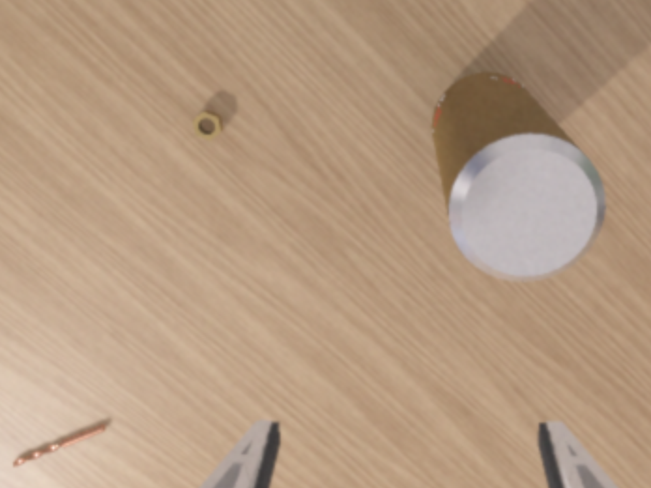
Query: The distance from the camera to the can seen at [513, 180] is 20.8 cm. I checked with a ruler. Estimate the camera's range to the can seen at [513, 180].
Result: 20.8 cm
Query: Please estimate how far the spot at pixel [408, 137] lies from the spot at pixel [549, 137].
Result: 12.3 cm
